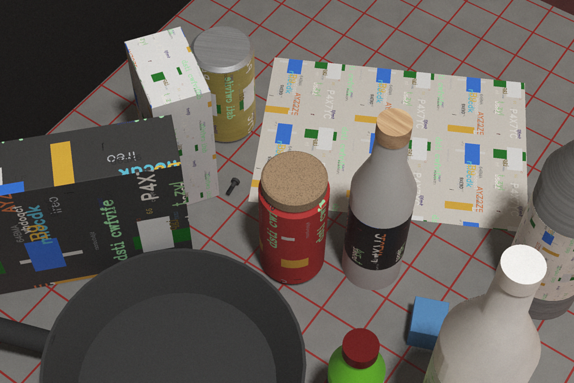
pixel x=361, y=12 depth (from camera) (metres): 1.17
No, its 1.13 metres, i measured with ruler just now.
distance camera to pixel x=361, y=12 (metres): 1.13
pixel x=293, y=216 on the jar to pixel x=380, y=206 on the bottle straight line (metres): 0.08
